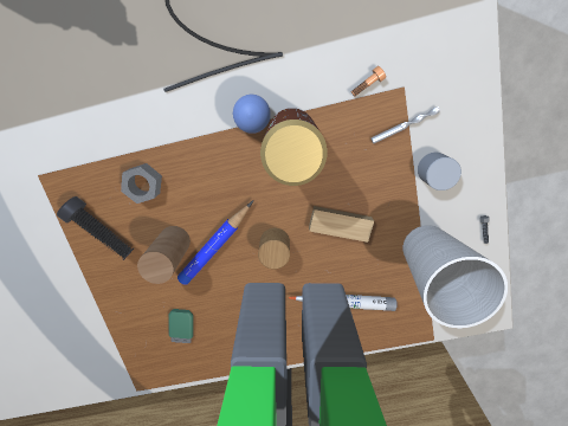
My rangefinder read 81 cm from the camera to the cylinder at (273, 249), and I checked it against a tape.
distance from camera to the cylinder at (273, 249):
81 cm.
